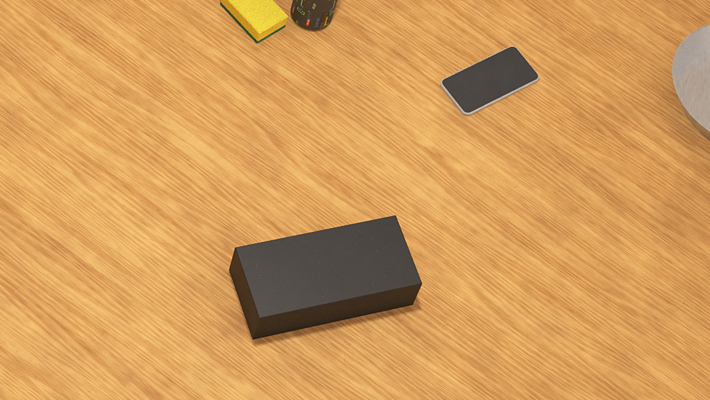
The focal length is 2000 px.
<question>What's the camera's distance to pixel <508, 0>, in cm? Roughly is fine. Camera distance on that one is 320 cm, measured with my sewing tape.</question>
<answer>320 cm</answer>
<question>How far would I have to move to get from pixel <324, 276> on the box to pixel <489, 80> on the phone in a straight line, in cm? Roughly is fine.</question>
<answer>49 cm</answer>
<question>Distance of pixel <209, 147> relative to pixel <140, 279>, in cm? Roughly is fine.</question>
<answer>25 cm</answer>
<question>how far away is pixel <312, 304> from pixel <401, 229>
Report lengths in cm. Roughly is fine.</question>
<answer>19 cm</answer>
